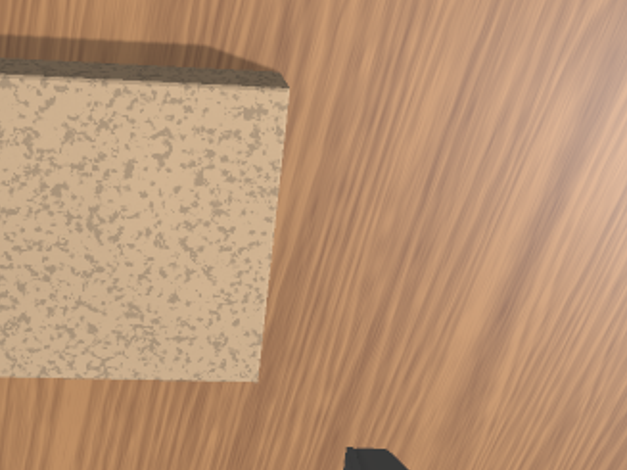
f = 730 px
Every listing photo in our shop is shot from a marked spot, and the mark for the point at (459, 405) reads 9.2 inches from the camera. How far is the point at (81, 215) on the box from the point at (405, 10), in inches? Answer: 3.6 inches
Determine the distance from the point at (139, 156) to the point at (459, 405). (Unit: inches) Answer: 5.1 inches
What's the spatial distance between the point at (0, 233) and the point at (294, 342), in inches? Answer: 3.5 inches
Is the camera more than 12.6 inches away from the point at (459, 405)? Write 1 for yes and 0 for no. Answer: 0
